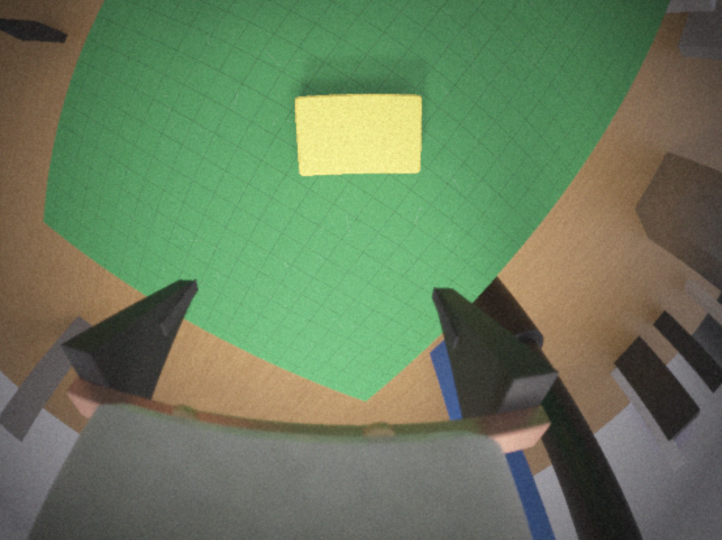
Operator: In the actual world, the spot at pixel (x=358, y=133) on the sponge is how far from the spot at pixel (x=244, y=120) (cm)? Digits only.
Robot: 11.6
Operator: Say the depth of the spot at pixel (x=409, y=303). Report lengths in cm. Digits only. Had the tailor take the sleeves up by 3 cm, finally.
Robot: 38.4
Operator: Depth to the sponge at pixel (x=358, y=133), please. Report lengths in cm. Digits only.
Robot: 25.3
